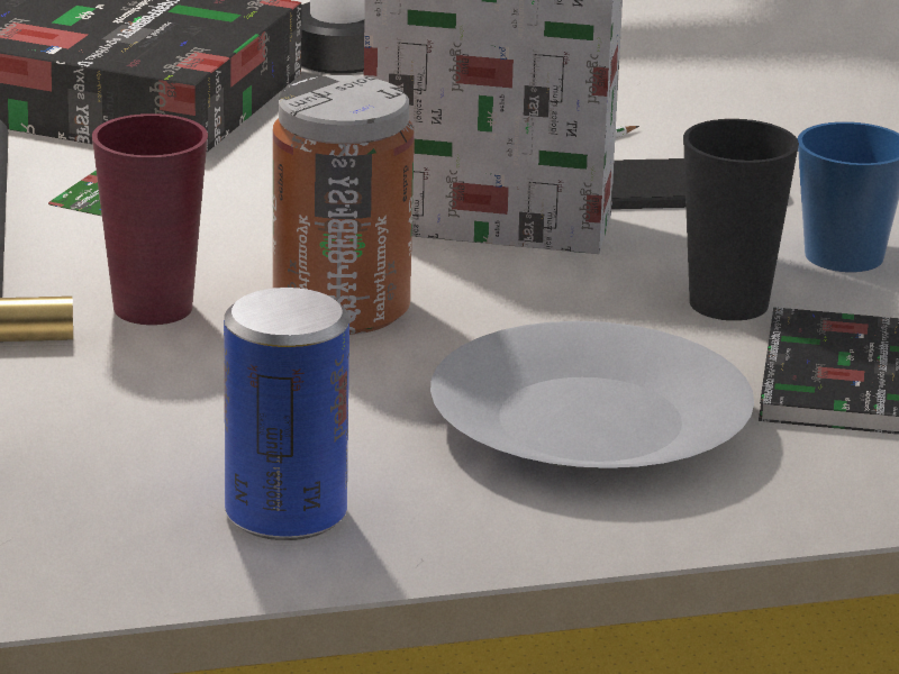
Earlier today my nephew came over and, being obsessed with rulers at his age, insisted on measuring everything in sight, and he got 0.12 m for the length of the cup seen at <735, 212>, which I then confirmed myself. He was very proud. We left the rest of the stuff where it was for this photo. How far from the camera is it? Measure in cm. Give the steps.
True size = 12.0 cm (as stated)
Endpoints: (741, 119), (741, 319)
Apparent size = 319 - 119 = 200 px
Focal length ≈ 3060 px
Distance = focal length × true size / apparent size = 3060 × 12.0 / 200 = 183.6 cm
